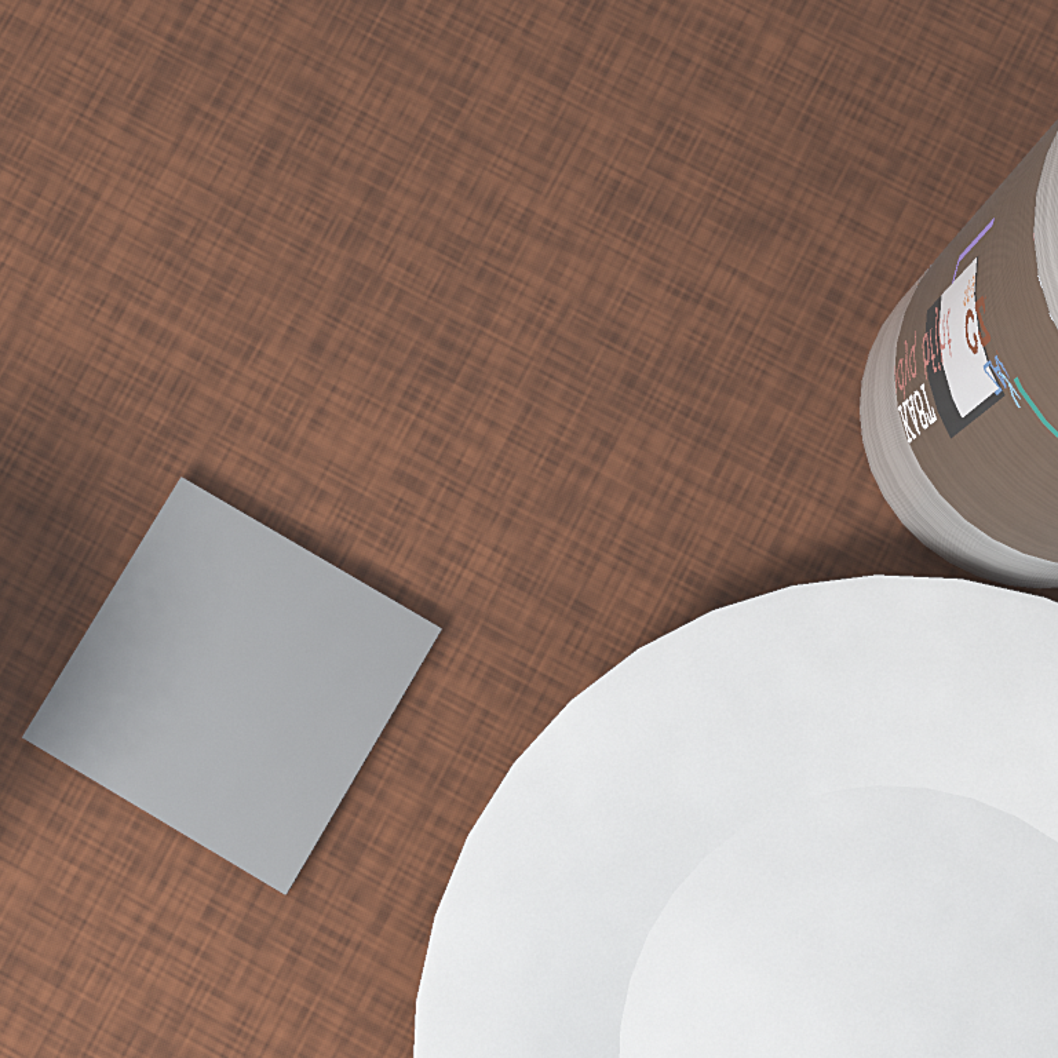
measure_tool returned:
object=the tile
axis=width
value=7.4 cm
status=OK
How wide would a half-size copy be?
3.7 cm
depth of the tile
54.9 cm
